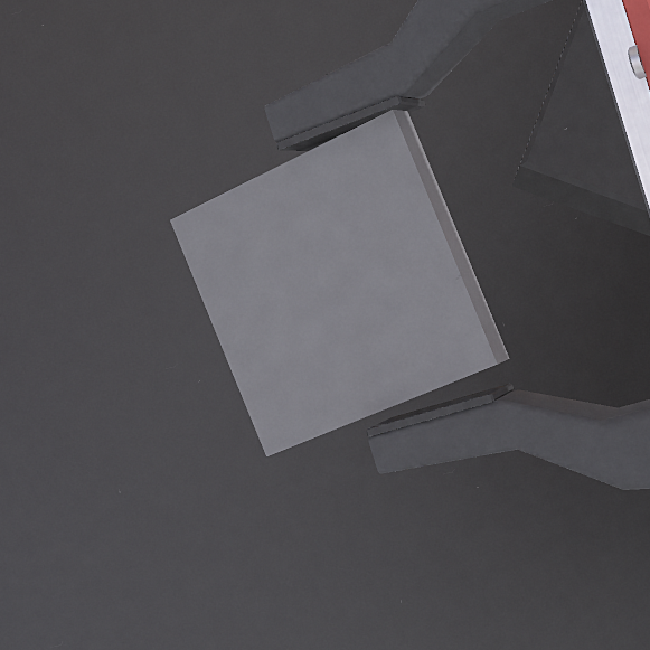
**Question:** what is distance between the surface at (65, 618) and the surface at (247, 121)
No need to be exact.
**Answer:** about 18 inches

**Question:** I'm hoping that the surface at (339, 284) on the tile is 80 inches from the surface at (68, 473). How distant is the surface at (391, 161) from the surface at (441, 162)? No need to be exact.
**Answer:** about 41 inches

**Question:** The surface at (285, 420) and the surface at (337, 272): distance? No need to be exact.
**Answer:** about 1 inch

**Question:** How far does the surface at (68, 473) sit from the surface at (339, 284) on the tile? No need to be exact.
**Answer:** about 39 inches

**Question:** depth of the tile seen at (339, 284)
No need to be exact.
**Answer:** about 10 inches

